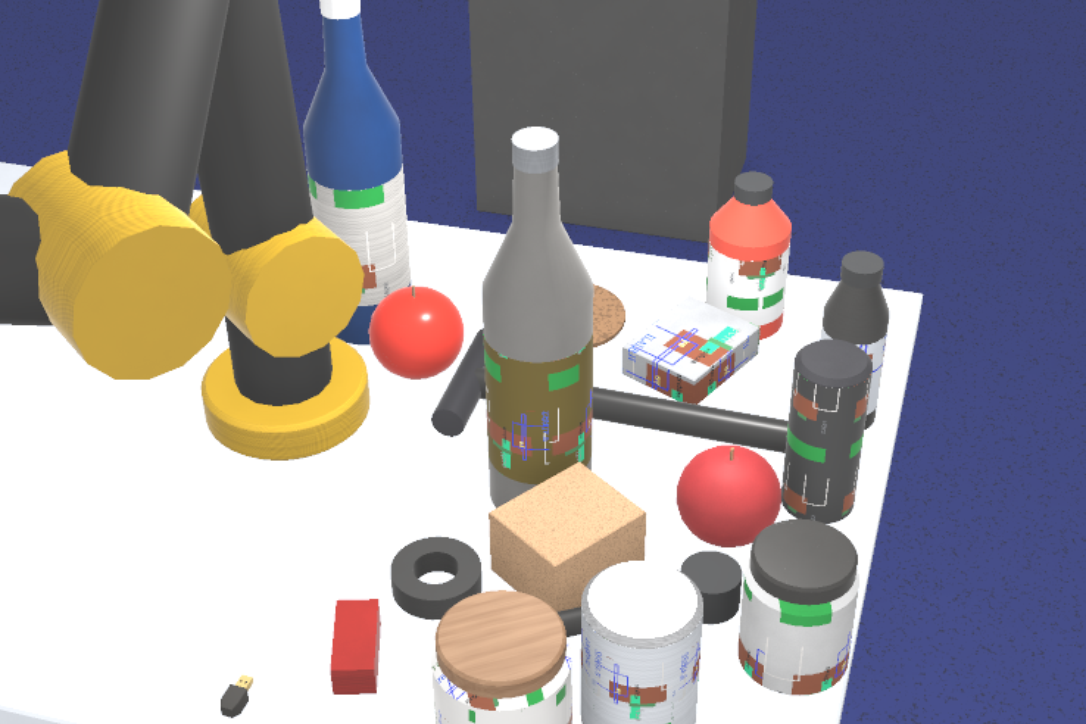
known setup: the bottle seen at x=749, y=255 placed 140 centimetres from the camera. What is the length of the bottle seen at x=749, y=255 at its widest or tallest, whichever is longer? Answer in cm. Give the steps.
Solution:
Depth = 140.0 cm (from the question)
Edges: (742, 318), (755, 173)
Apparent size = sqrt((755 - 742)^2 + (318 - 173)^2) = 146 px
Focal length: about 1740 px
Real size = depth * apparent size / focal length = 140.0 * 146 / 1740 = 11.7 cm
